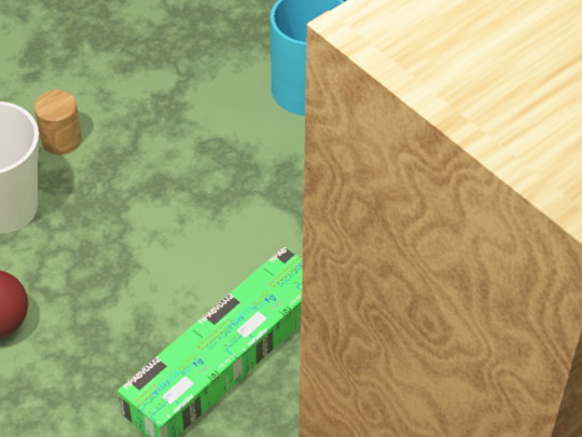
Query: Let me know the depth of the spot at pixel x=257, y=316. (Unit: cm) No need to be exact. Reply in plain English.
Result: 117 centimetres, roughly.
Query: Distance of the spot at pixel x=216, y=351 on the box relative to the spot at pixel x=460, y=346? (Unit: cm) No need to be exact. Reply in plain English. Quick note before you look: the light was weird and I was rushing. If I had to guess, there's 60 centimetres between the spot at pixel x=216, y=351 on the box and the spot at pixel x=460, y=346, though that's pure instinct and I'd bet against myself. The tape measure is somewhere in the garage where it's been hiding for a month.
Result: About 37 centimetres, straight-line.
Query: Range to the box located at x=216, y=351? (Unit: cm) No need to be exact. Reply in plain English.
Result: Looks like 115 centimetres.
